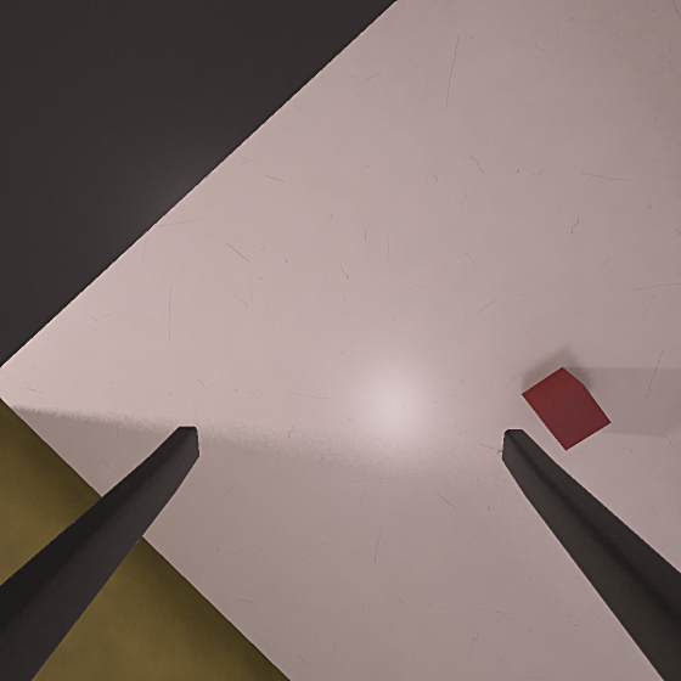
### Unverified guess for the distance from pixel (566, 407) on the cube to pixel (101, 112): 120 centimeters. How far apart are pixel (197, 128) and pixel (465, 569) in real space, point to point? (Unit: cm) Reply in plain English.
Going straight from pixel (197, 128) to pixel (465, 569) covers 126.9 centimeters.

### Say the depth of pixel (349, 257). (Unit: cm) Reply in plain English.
The range from the camera to pixel (349, 257) is 44.7 centimeters.

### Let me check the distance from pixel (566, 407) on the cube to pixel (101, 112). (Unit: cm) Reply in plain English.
Pixel (566, 407) on the cube and pixel (101, 112) are 142.2 centimeters apart.

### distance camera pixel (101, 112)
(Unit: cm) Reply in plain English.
Along the camera's viewing axis, pixel (101, 112) is 130.8 centimeters out.

